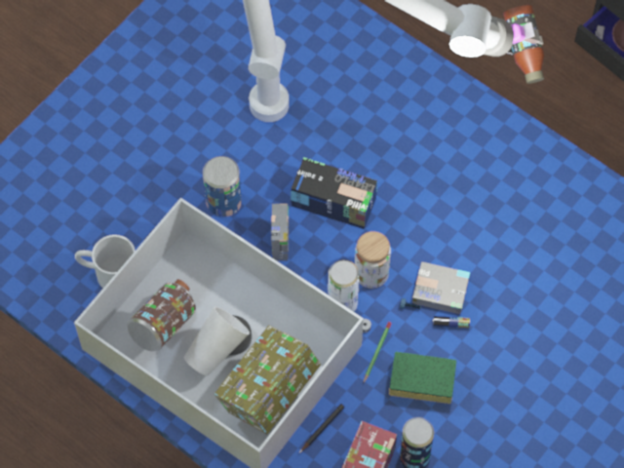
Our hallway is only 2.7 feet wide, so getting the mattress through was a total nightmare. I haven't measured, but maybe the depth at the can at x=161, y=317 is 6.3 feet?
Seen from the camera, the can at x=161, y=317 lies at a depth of 10.2 feet.
